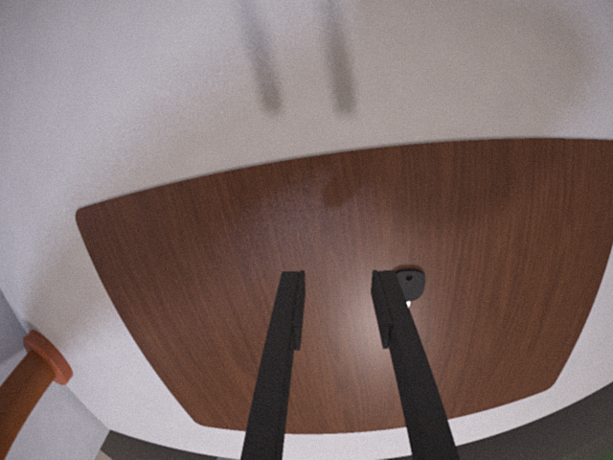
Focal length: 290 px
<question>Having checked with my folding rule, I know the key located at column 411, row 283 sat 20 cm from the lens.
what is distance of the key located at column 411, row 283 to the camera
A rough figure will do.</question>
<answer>20 cm.</answer>
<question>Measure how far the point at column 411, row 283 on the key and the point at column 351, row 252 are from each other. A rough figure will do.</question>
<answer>Roughly 5 cm.</answer>
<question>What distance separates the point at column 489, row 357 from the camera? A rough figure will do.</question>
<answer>Roughly 23 cm.</answer>
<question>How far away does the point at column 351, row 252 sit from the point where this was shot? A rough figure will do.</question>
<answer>Roughly 20 cm.</answer>
